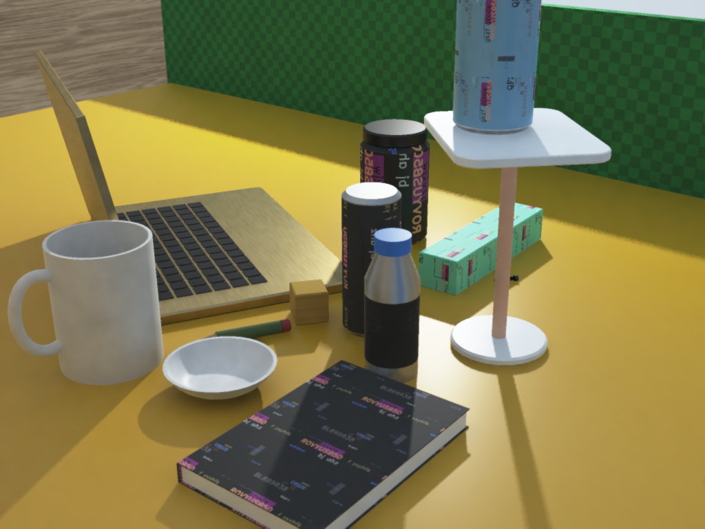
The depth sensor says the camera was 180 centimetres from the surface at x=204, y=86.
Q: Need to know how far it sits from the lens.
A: 180 centimetres.
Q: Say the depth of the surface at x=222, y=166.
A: 134 centimetres.
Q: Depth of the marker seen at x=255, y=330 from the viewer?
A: 84.2 centimetres.
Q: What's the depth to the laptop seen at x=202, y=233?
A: 105.6 centimetres.
